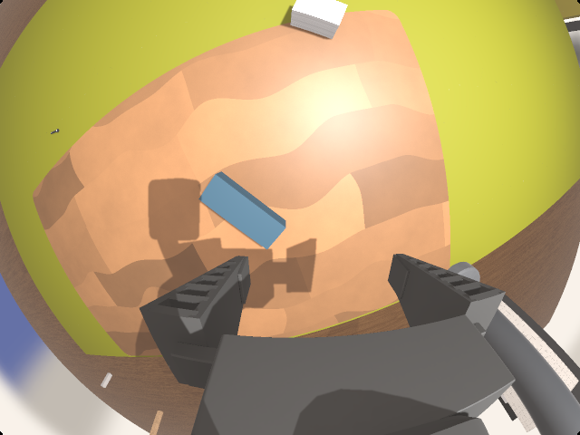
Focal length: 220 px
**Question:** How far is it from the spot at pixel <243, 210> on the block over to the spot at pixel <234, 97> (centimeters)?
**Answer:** approx. 10.7 centimeters

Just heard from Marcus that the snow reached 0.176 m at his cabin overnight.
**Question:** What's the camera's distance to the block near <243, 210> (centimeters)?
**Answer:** approx. 19.6 centimeters

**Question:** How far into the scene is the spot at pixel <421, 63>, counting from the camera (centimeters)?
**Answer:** approx. 17.3 centimeters

